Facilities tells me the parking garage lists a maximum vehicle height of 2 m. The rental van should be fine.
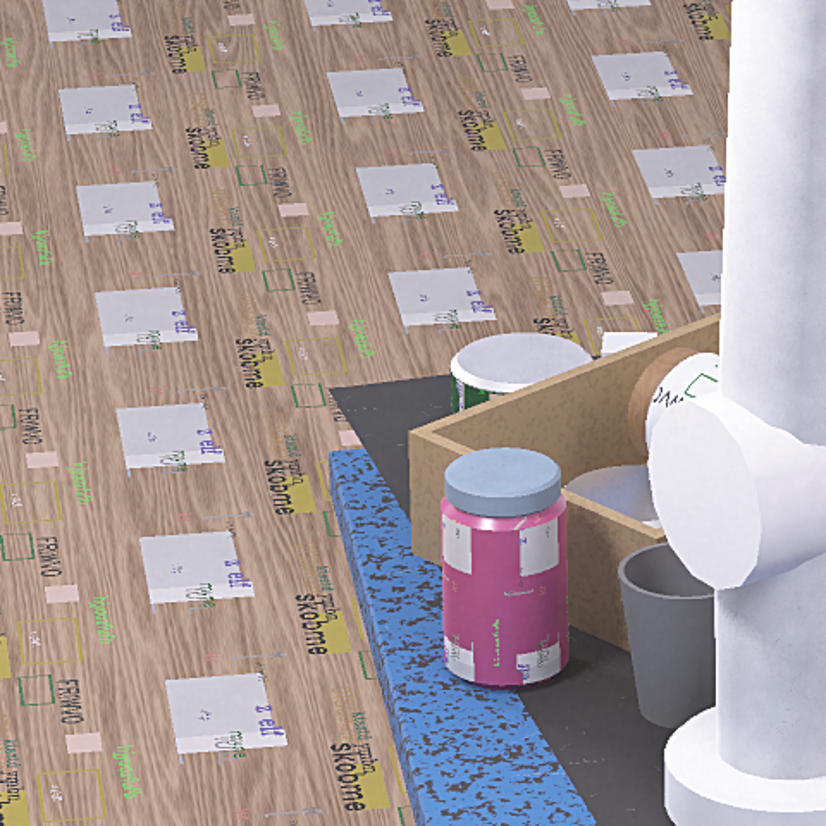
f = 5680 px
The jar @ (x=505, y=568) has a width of 0.07 m.
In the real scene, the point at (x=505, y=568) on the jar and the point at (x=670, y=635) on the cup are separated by 0.1 m, point to point.
